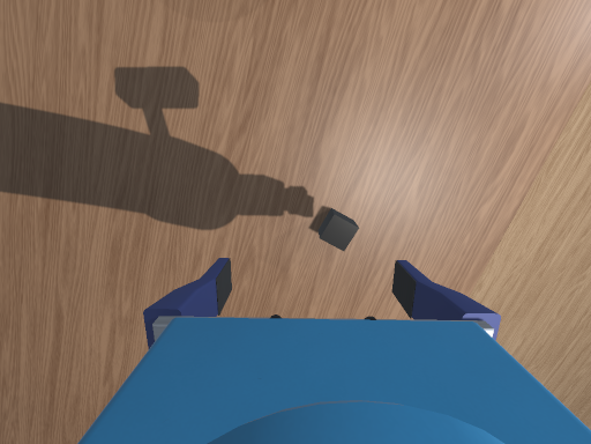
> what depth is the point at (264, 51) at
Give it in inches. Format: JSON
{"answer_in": 9.9}
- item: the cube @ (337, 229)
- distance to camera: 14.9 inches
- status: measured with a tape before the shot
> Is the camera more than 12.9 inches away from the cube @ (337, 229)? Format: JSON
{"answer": true}
